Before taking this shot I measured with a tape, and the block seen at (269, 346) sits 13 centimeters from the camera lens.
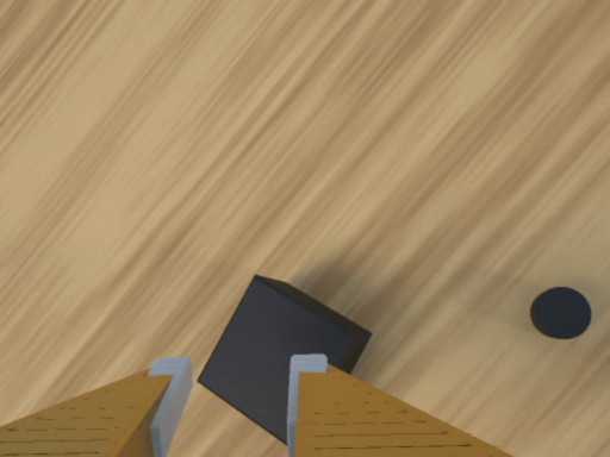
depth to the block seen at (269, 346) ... 13 centimeters
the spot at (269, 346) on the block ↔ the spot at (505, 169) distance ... 8 centimeters
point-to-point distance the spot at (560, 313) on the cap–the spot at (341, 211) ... 6 centimeters
